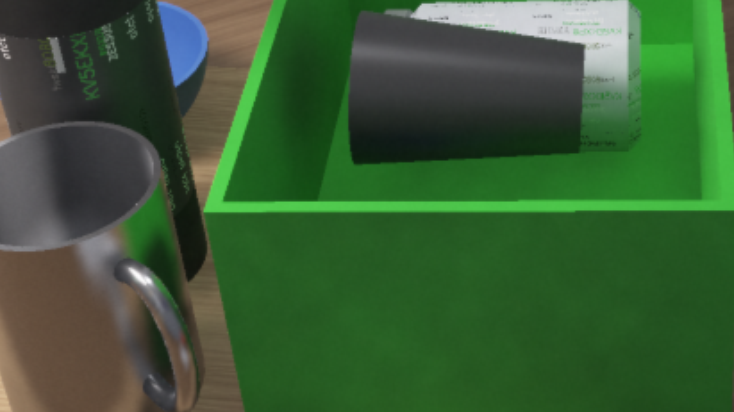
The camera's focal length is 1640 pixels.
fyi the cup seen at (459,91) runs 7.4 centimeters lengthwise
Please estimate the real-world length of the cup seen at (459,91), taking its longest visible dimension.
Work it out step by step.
Real span ≈ 7.4 cm, as given
There's nothing to calculate: the length is 7.4 cm.
